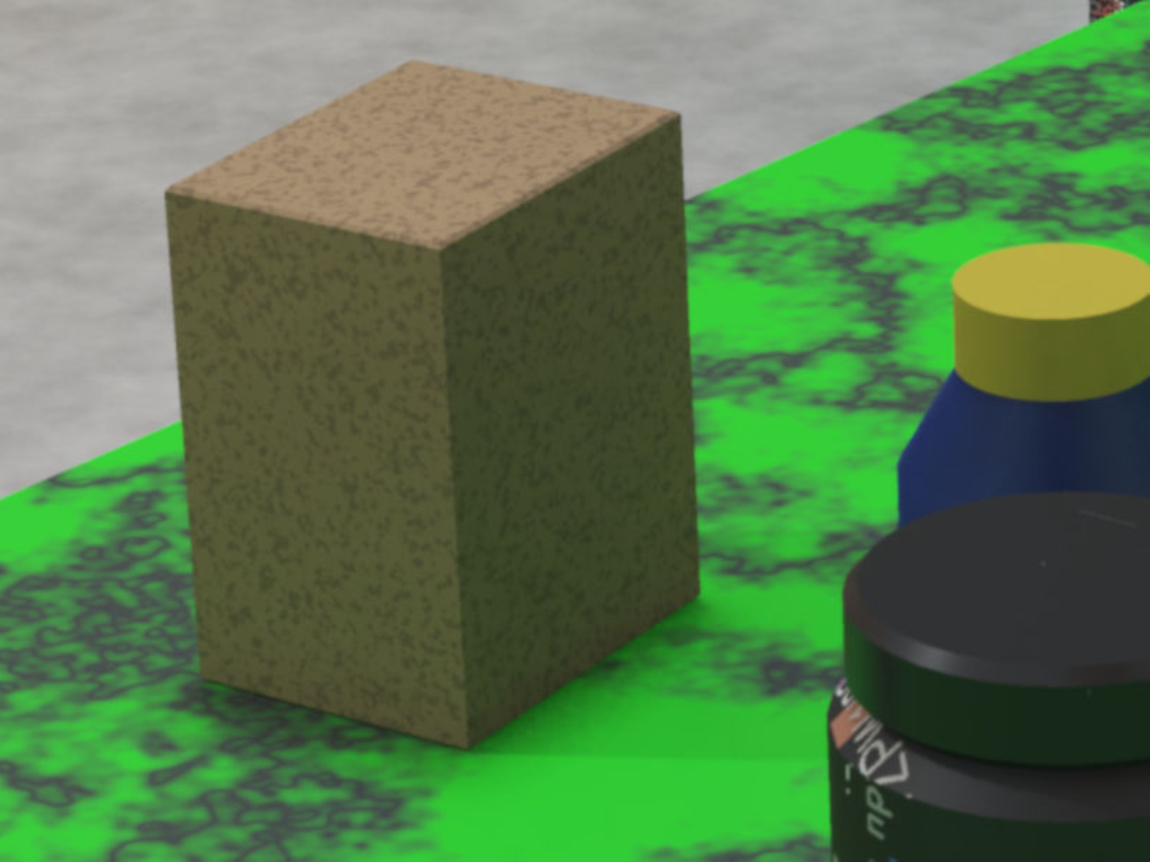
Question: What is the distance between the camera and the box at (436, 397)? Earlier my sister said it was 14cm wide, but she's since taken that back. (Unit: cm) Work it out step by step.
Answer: True size ≈ 8.7 cm
Edges: (182, 416), (691, 395)
Size in the image = sqrt((691 - 182)^2 + (416 - 395)^2) = 509 px
Focal length ≈ 6250 px
Depth = focal length * true size / size in the image = 6250 * 8.7 / 509 = 106.8 cm
